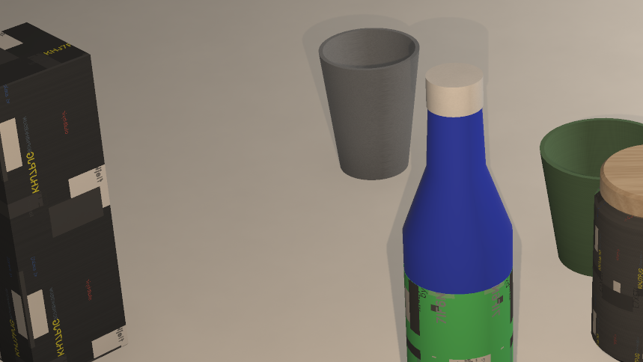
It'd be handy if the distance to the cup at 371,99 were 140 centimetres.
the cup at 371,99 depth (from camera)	127.1 centimetres.
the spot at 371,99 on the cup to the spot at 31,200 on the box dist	31.1 centimetres.
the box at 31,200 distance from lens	104.9 centimetres.
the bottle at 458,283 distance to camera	95.4 centimetres.
